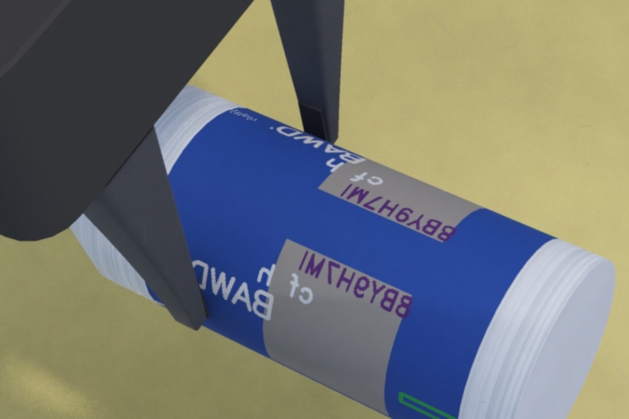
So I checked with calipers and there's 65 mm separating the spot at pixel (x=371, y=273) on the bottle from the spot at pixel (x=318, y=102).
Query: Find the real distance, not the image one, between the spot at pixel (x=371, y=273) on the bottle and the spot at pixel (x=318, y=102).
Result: I'll go with the given 65 mm.
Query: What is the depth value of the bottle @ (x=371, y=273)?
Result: Depth: 419 mm.
